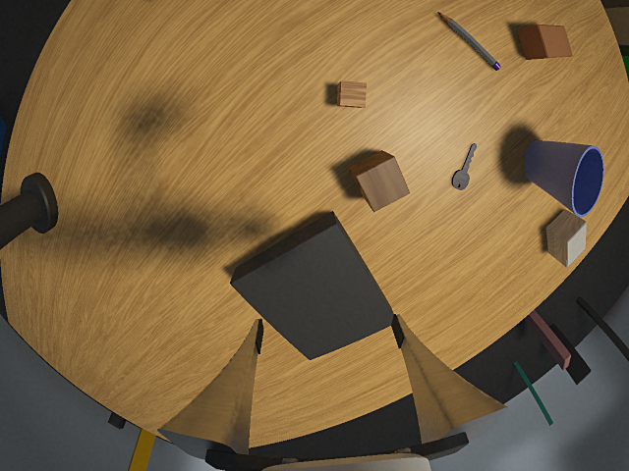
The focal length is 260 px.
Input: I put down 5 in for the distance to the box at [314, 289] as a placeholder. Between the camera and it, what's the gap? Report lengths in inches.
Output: 10.1
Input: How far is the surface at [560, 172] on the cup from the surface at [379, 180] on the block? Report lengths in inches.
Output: 7.9
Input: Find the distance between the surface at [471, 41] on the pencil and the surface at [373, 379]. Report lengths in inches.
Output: 19.9
